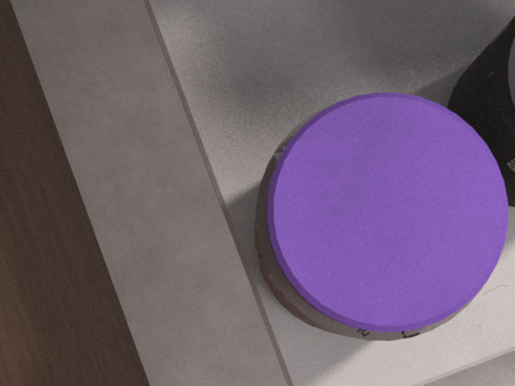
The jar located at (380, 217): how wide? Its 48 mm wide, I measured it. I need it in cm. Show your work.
True size: about 4.8 cm (given)
No estimate is needed, so the answer is 4.8 cm.
